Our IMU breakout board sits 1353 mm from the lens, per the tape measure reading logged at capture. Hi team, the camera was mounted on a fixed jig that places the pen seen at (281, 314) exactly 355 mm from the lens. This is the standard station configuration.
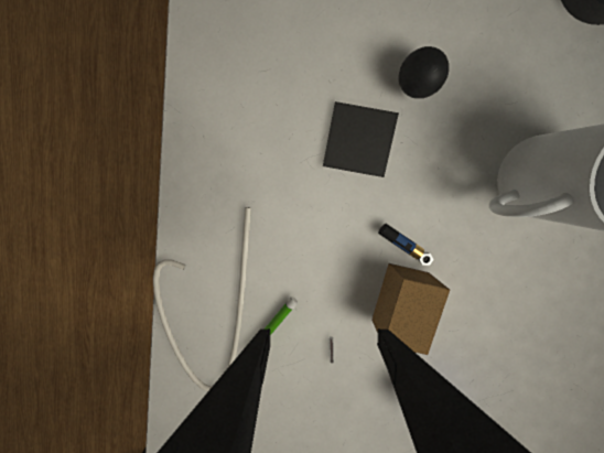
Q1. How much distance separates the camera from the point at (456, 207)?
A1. 338 mm

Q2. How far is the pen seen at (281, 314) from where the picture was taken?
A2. 355 mm

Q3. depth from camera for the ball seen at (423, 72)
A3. 269 mm

